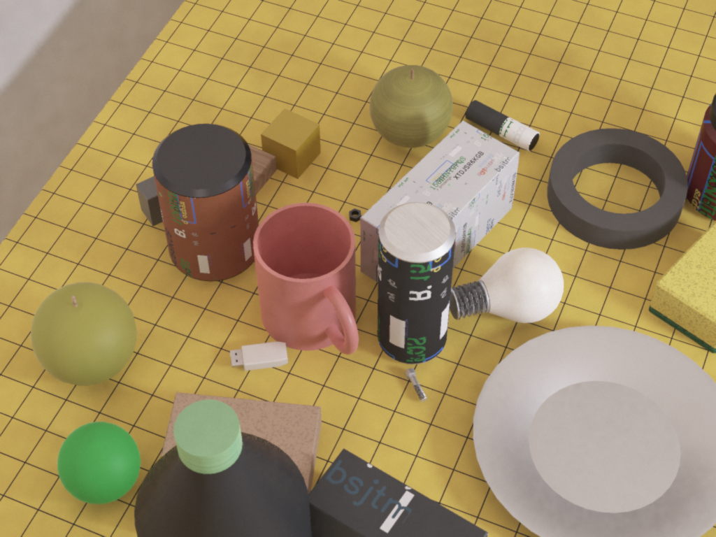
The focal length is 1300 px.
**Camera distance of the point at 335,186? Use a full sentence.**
The point at 335,186 is at a depth of 109.2 centimetres.

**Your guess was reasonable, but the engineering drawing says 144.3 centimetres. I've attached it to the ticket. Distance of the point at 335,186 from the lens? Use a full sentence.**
The point at 335,186 sits 144.3 centimetres from the camera.

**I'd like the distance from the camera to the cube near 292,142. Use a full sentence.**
The camera depth at the cube near 292,142 is 142 centimetres.

